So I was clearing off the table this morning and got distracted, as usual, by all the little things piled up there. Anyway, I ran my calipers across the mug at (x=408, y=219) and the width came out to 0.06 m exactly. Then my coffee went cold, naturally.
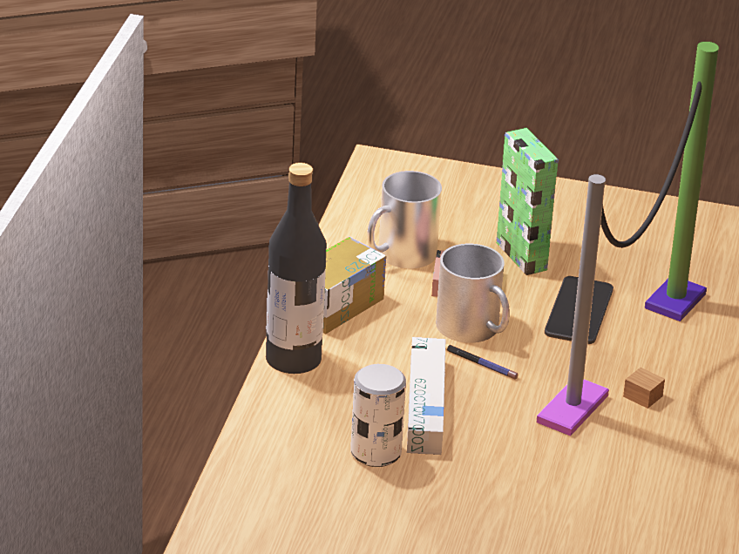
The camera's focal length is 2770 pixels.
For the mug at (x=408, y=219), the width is 0.06 m.
